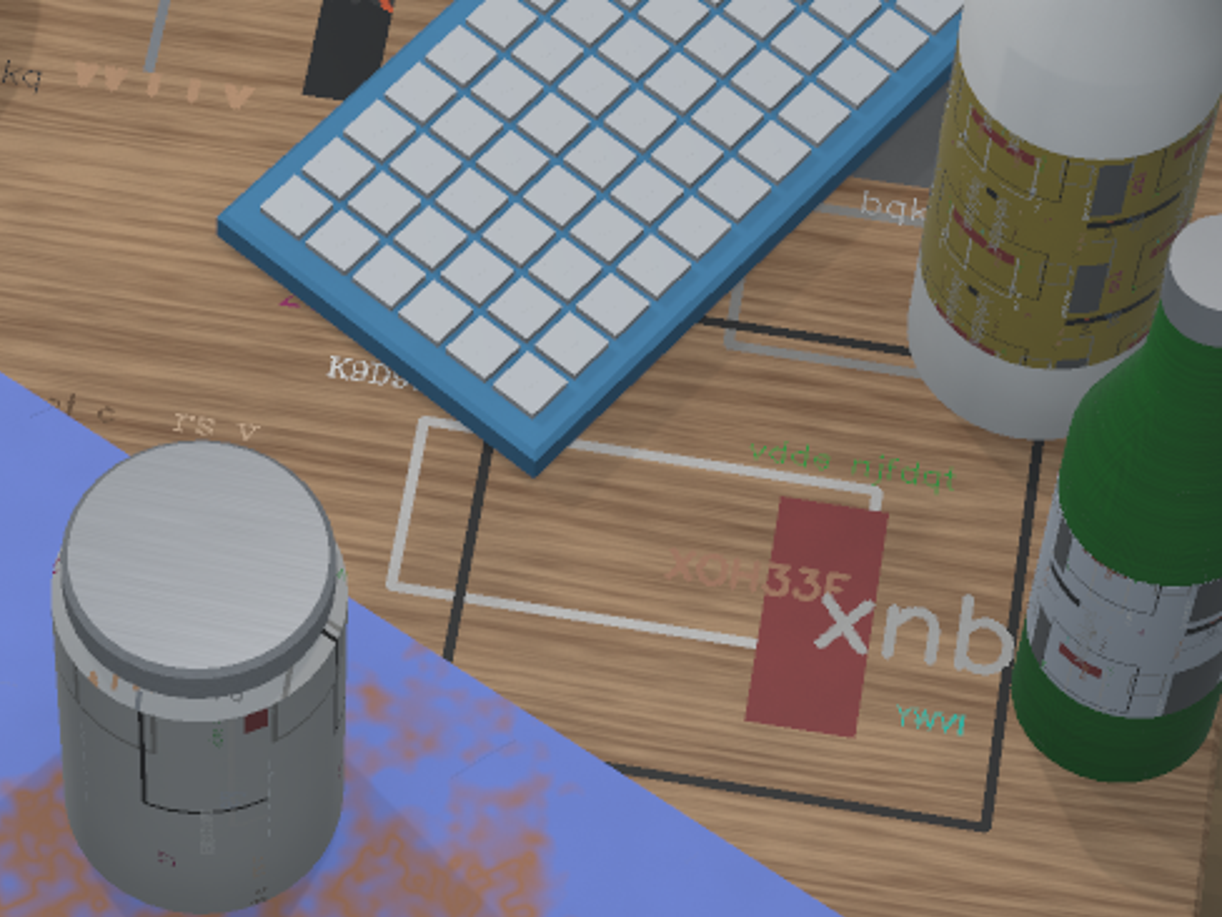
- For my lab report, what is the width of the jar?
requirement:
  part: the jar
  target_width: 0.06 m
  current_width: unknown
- 0.08 m
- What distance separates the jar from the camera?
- 1.51 m
